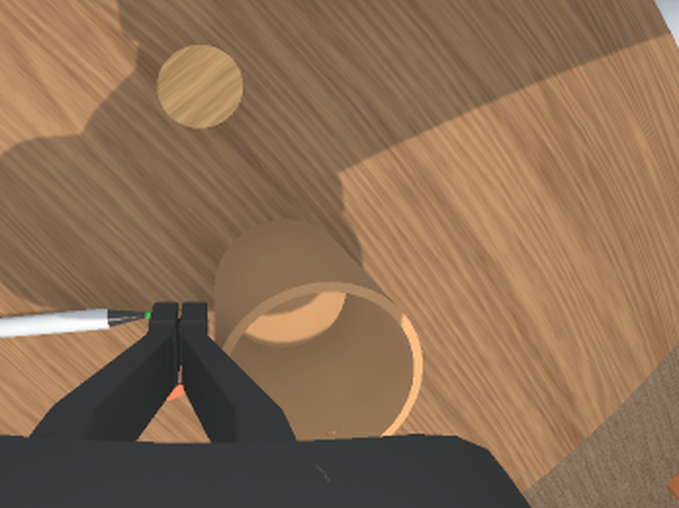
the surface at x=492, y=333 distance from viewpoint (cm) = 28
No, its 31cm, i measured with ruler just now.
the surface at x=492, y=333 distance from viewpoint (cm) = 31
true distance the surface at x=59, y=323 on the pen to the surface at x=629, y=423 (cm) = 220
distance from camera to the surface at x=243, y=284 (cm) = 19
